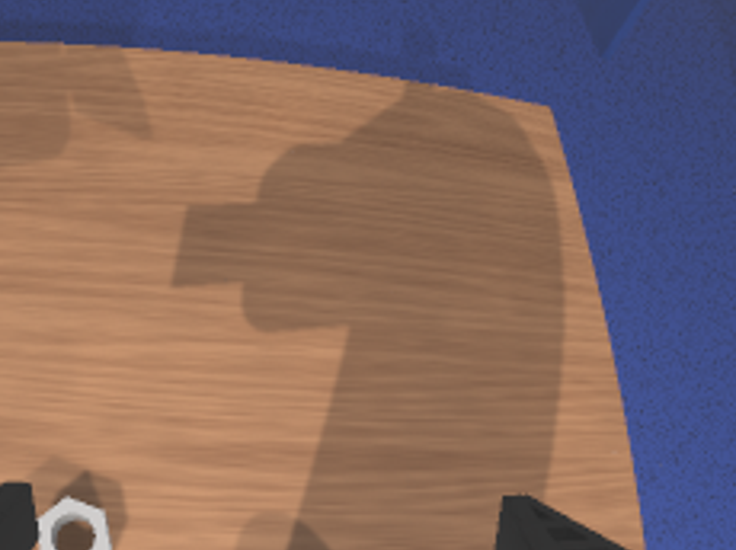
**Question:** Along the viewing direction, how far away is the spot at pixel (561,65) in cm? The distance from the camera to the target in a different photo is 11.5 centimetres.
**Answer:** about 204.2 centimetres

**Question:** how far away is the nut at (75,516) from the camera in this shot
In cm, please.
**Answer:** about 23.3 centimetres

